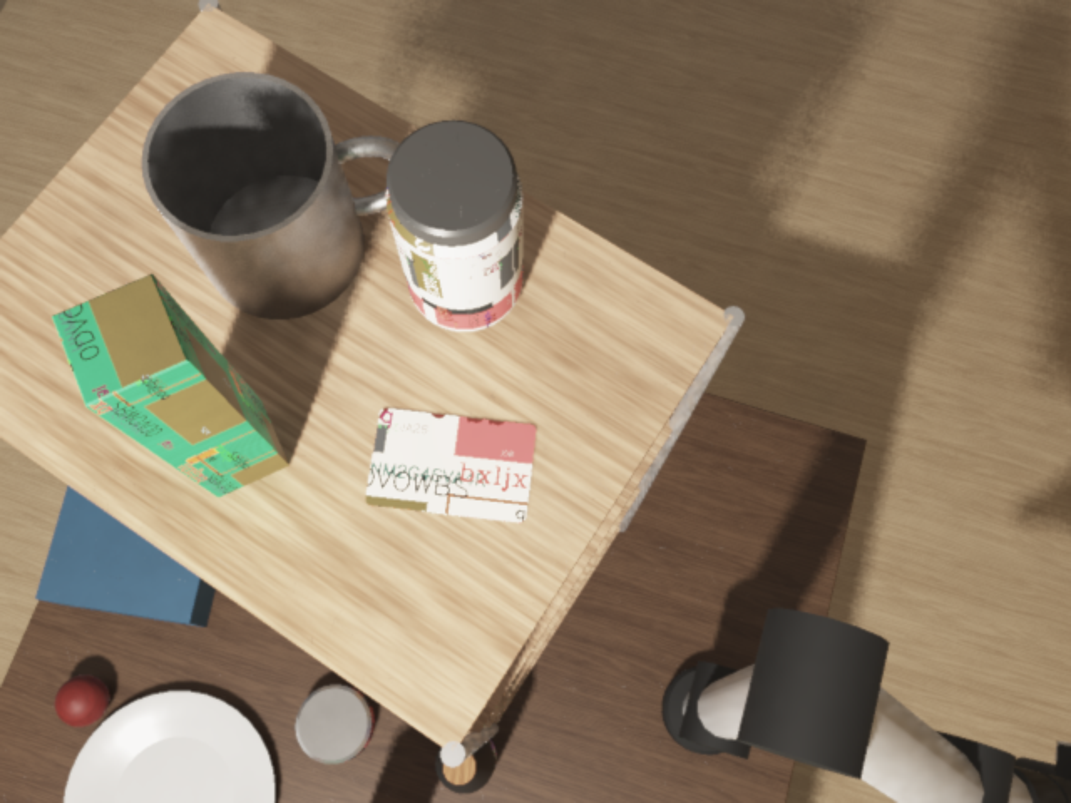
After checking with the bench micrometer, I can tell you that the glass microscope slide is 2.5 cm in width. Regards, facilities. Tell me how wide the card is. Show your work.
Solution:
Distance ~ 55.7 cm
Edges: (445, 512), (455, 417)
Apparent size = sqrt((455 - 445)**2 + (512 - 417)**2) = 96 px
Focal length ~ 1040 px
Actual size = distance * apparent size / focal length = 55.7 * 96 / 1040 = 5.1 cm
